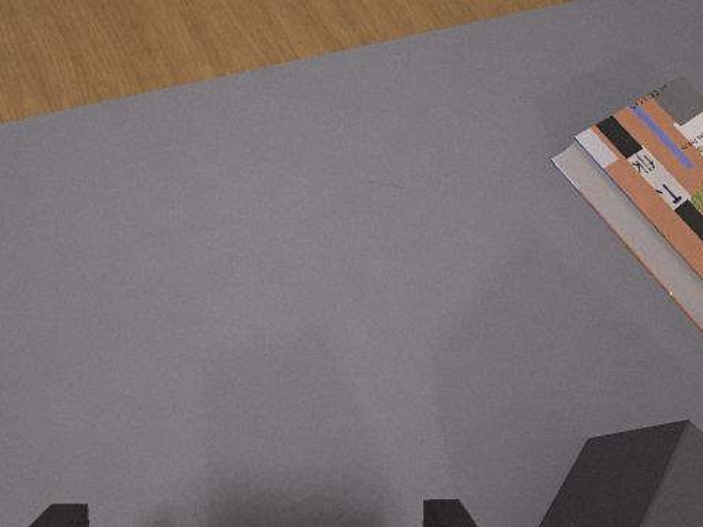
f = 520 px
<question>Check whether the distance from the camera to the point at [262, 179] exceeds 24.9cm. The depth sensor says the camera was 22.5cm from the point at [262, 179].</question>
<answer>nope</answer>
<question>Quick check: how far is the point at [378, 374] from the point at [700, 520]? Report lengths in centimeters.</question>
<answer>10.7cm</answer>
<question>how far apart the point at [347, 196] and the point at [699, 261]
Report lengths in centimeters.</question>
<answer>16.8cm</answer>
